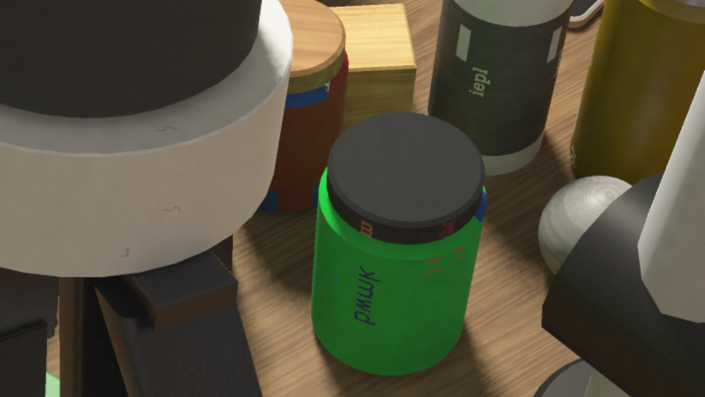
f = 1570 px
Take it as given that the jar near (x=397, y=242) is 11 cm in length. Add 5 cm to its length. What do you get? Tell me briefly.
That would be 16 cm.
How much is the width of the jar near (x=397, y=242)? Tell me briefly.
6.3 cm wide.
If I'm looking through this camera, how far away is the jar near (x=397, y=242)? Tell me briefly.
Depth: 58.8 cm.
